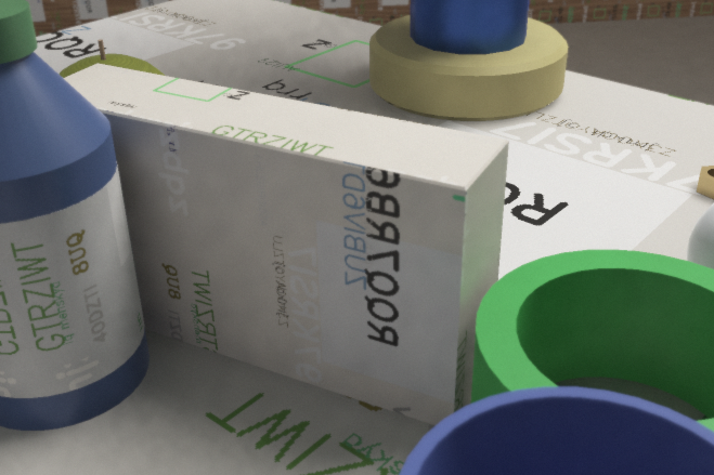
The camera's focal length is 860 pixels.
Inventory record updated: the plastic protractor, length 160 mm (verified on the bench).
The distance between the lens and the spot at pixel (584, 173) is 470 mm.
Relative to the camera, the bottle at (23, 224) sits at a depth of 265 mm.
